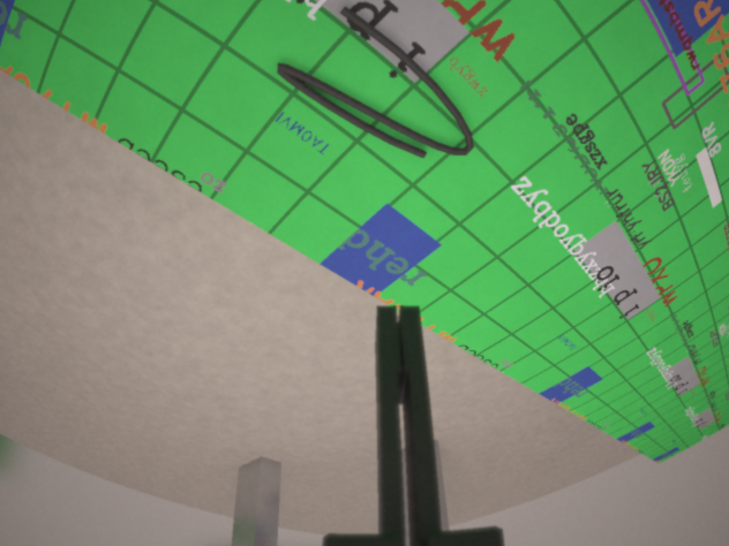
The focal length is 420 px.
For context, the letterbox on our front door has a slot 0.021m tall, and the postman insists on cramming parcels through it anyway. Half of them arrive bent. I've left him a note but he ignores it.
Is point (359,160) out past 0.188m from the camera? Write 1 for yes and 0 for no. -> 1
